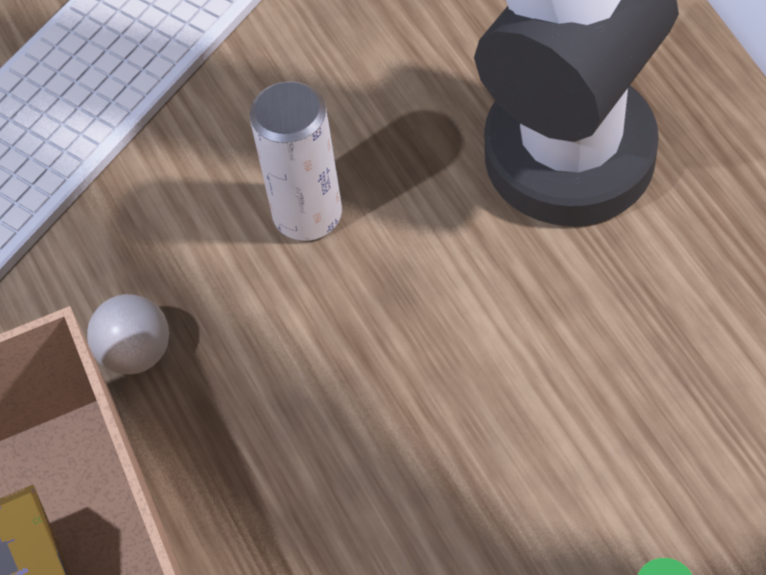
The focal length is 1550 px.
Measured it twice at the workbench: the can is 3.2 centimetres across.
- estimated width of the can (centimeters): 3.2
